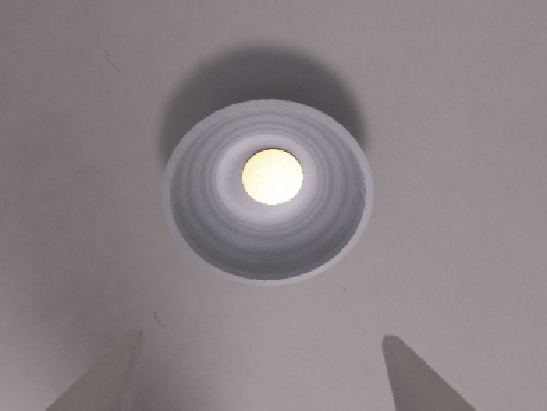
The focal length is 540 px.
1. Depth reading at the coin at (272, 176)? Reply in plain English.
The coin at (272, 176) is at a depth of 223 mm.
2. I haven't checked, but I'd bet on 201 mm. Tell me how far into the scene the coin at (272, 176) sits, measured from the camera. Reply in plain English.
The depth at the coin at (272, 176) is 223 mm.
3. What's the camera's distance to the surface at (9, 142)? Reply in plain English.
The range from the camera to the surface at (9, 142) is 219 mm.
